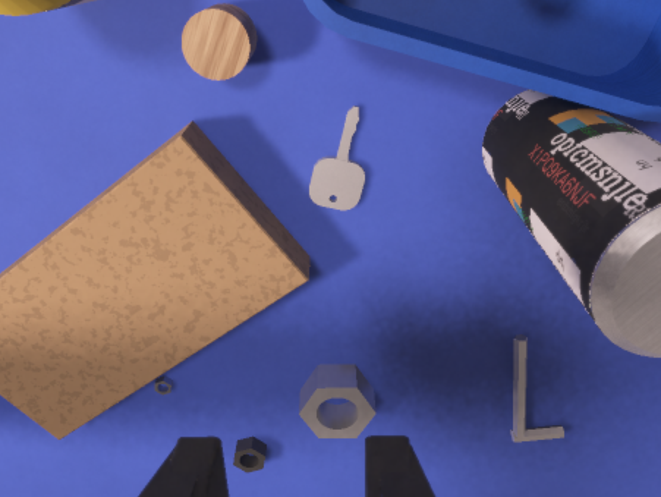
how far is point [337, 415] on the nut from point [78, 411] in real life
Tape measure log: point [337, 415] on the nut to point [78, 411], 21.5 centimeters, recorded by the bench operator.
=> Using the given value, 21.5 centimeters.
